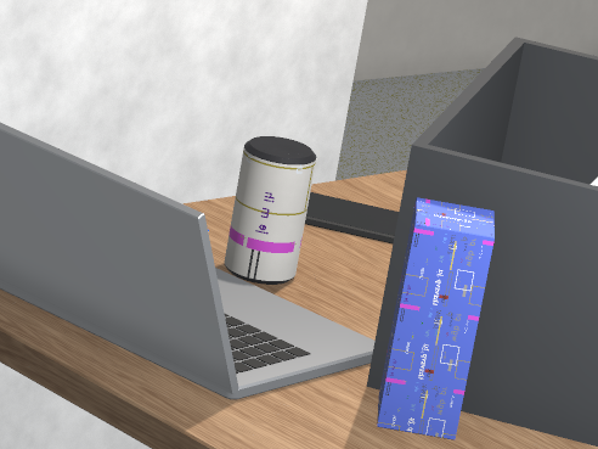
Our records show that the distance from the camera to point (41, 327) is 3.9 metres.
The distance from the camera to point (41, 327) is 3.9 metres.
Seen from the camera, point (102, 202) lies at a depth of 3.8 metres.
